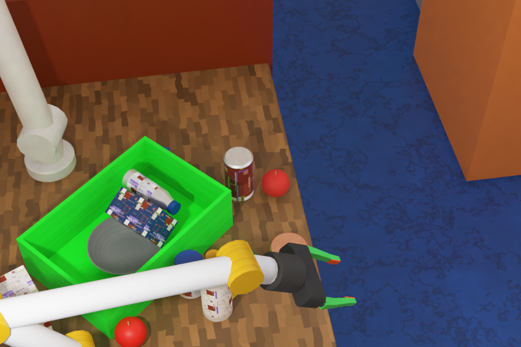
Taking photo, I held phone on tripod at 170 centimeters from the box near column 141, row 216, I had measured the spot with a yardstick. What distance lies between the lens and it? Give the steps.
Distance ≈ 170.0 cm (as stated)
No estimate is needed, so the answer is 170.0 cm.
